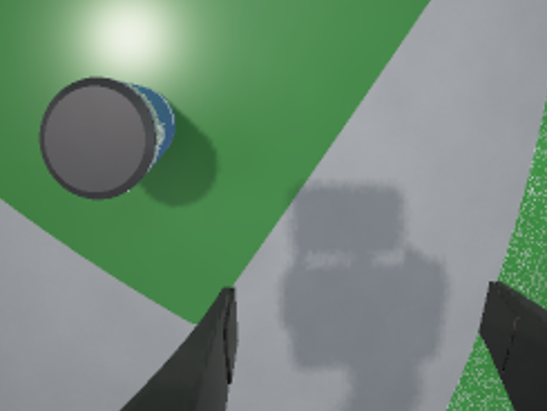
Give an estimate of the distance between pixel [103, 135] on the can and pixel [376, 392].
32.9cm
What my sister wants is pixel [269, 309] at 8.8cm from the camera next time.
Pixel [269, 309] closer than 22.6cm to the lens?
no
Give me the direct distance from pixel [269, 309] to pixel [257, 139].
13.2cm
